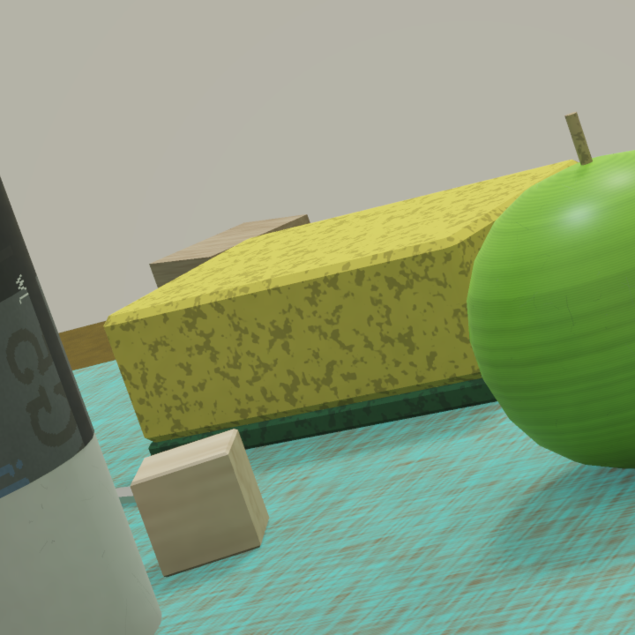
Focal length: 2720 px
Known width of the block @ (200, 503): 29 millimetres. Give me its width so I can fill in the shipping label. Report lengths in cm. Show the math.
Physical size: about 2.9 cm (as stated)
So the width is 2.9 cm.
